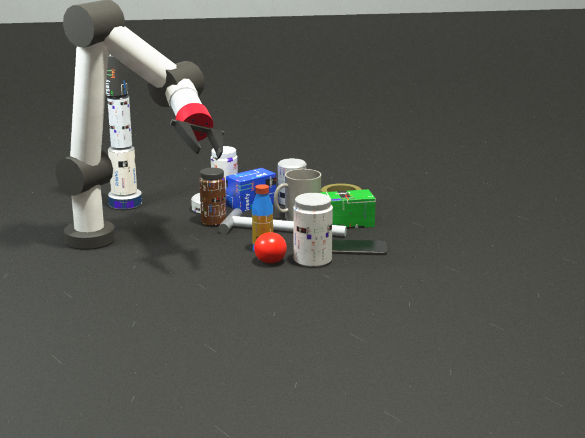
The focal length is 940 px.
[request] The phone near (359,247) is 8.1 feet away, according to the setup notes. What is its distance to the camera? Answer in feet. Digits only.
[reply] 8.1
